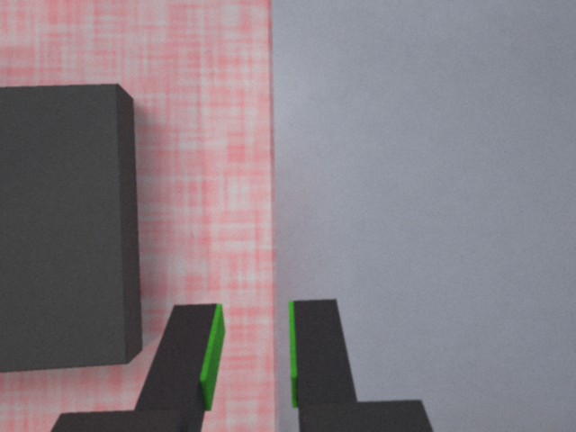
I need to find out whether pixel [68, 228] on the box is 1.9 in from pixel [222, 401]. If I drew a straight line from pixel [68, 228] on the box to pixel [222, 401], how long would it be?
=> 3.8 in.
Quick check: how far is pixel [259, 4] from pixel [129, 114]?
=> 3.1 in.
